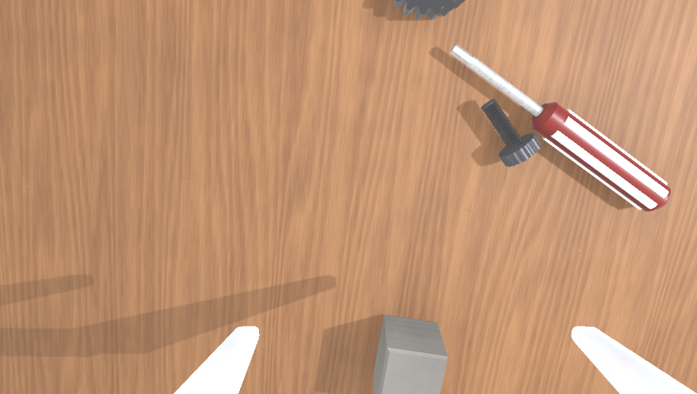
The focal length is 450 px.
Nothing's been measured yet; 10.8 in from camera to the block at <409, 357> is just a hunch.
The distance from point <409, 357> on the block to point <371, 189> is 3.4 in.
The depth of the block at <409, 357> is 8.6 in.
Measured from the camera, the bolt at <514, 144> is 8.5 in away.
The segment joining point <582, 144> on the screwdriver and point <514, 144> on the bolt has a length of 1.2 in.
